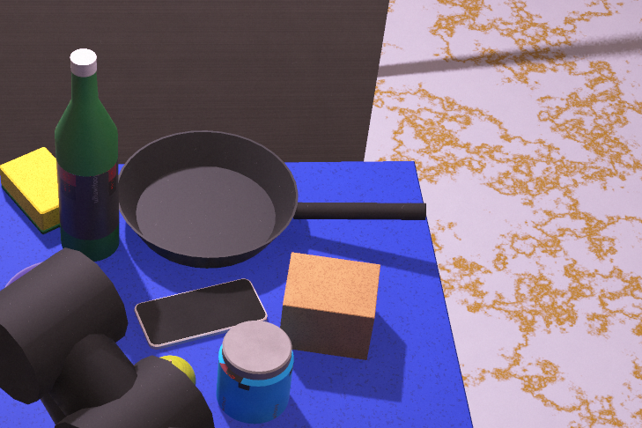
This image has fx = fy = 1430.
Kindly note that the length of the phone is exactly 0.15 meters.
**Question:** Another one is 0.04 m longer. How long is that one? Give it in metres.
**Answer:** Going by the figure you gave, it's 0.19 m.

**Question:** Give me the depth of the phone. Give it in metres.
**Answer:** Depth: 1.73 m.

